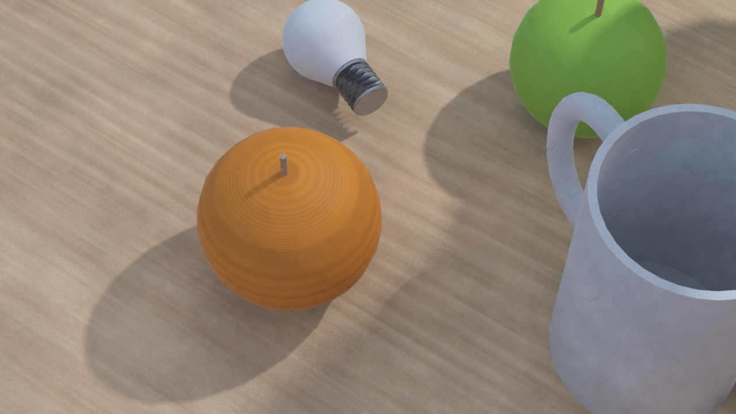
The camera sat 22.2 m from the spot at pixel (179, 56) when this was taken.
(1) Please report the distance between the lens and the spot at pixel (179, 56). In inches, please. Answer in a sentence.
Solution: About 22.2 inches, going by the photo. Is 22.2 m a typo?
